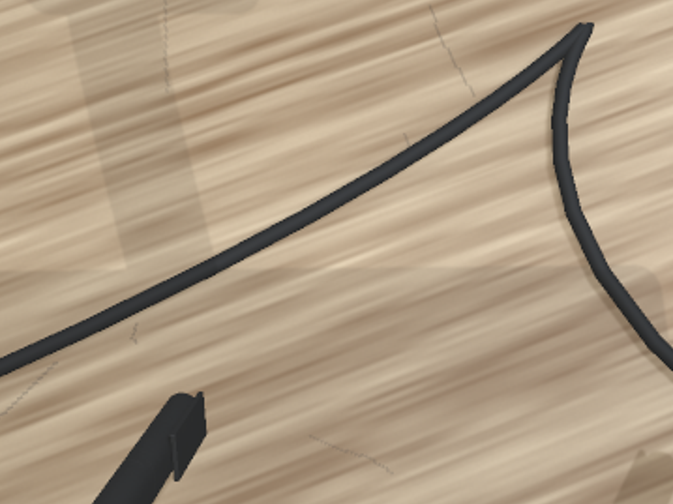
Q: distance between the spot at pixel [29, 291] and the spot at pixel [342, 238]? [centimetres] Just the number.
7.1
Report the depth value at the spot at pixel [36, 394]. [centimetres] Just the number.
20.8
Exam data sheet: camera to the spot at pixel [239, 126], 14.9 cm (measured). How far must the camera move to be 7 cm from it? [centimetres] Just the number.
7.9
